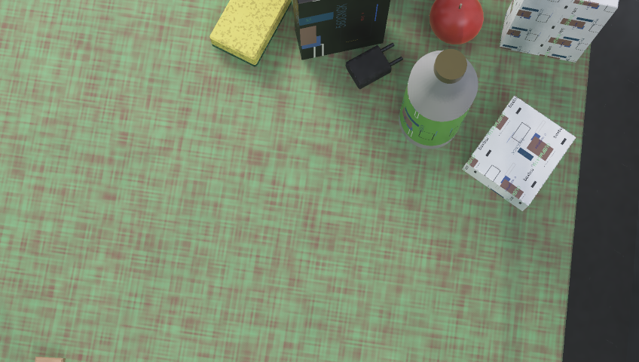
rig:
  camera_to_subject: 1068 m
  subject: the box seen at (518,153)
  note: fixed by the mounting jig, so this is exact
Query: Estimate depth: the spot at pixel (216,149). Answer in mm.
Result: 1105 mm
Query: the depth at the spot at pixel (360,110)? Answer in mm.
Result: 1114 mm
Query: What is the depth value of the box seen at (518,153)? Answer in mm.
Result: That 1068 m doesn't fit this picture. I'd estimate 1068 mm.
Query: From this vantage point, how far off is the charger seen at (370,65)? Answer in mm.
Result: 1103 mm
